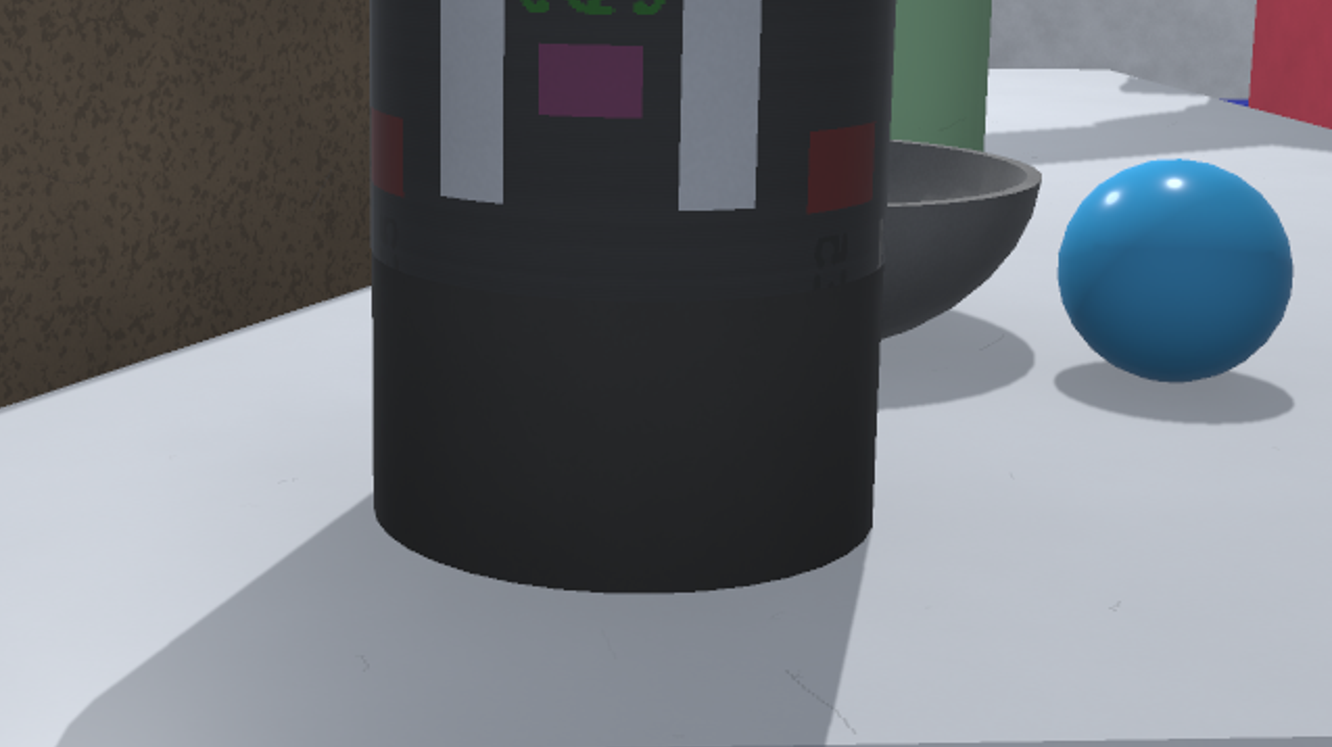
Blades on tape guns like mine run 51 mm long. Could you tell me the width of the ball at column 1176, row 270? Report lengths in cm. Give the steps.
Depth ≈ 35.3 cm
Edges: (1071, 218), (1278, 322)
Apparent size = √((1278 − 1071)² + (322 − 218)²) = 232 px
Focal length ≈ 1890 px
Physical size = depth × apparent size ÷ focal length = 35.3 × 232 ÷ 1890 = 4.3 cm
